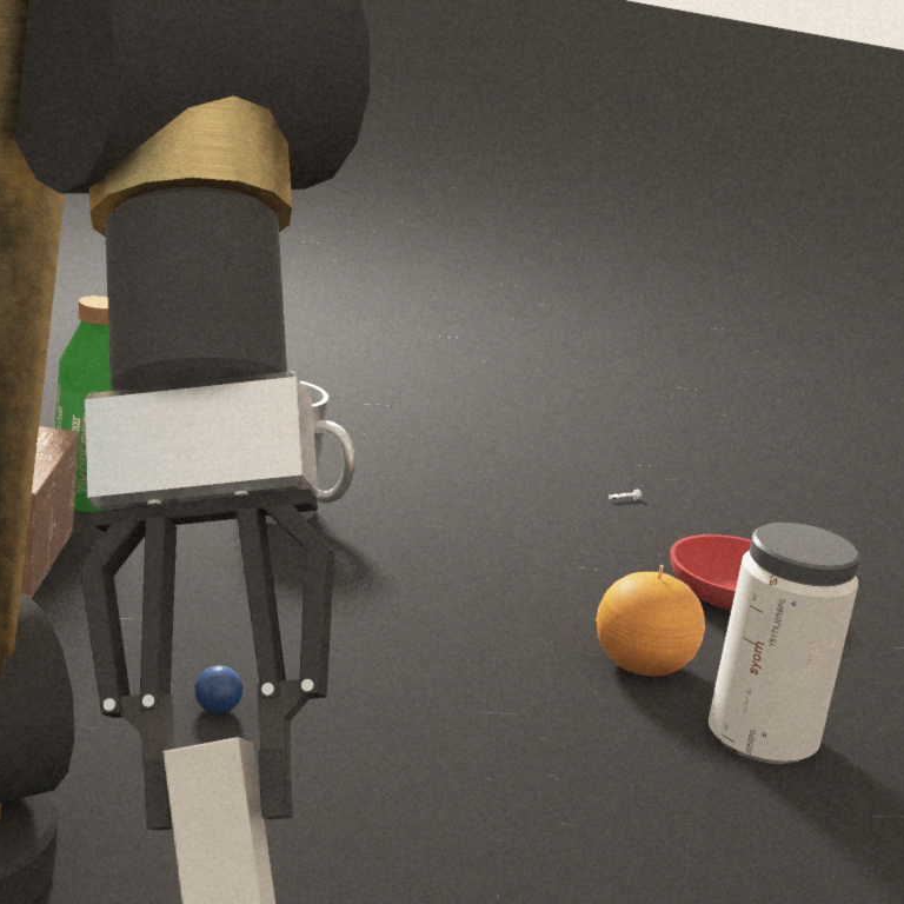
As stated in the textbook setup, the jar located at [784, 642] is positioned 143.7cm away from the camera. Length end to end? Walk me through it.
Distance from the camera ~ 143.7 cm (your figure)
Opposite edges: (755, 760), (811, 526)
Apparent size = sqrt((811 - 755)**2 + (760 - 526)**2) = 241 px
Focal length ~ 1770 px
Physical size = distance from the camera * apparent size / focal length = 143.7 * 241 / 1770 = 19.6 cm
